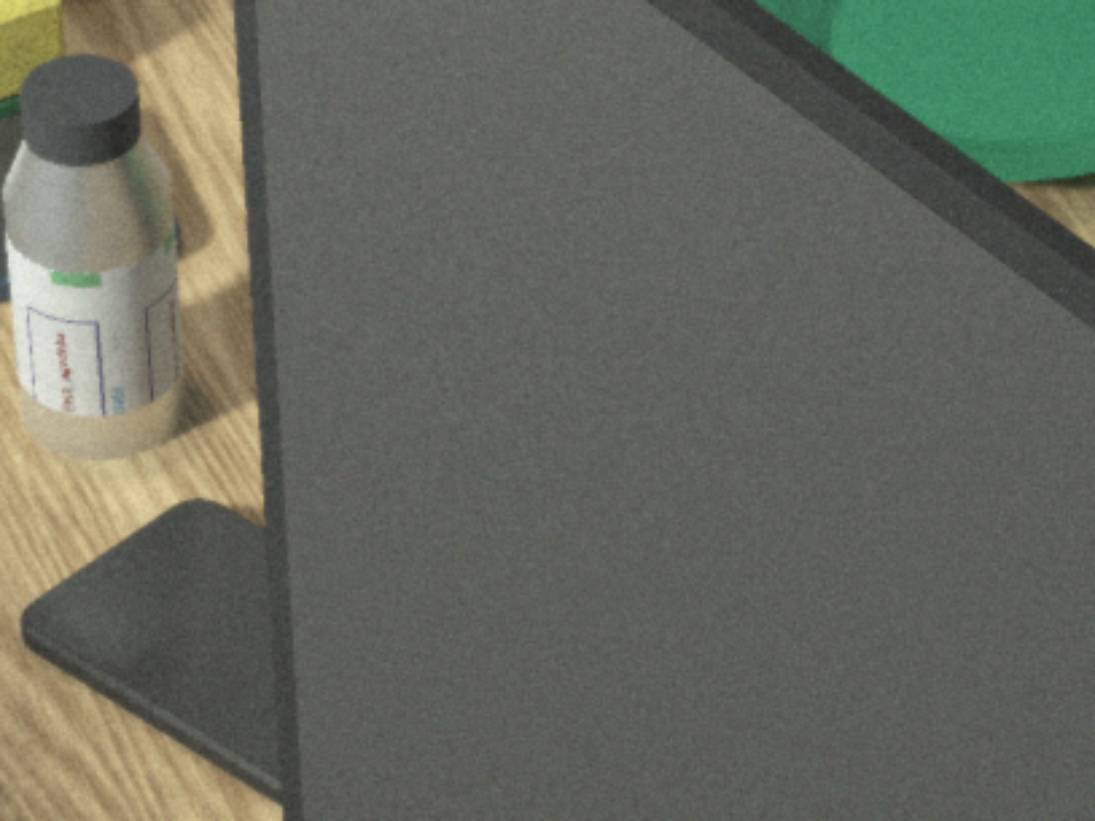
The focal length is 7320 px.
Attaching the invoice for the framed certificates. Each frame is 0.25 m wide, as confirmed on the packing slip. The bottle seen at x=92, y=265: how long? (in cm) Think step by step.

Depth ≈ 186.9 cm
Opposite edges: (76, 54), (107, 460)
Apparent size = sqrt((107 - 76)^2 + (460 - 54)^2) = 407 px
True size = depth * apparent size / focal length = 186.9 * 407 / 7320 = 10.4 cm
